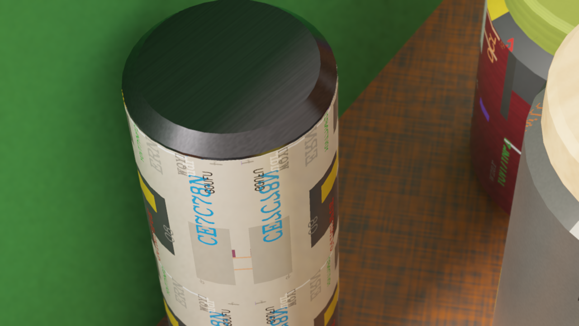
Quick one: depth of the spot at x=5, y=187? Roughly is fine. Roughly 12 inches.
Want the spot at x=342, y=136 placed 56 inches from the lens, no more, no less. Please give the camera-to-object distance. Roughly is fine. 18 inches or so.
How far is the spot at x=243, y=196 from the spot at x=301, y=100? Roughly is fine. roughly 1 inch
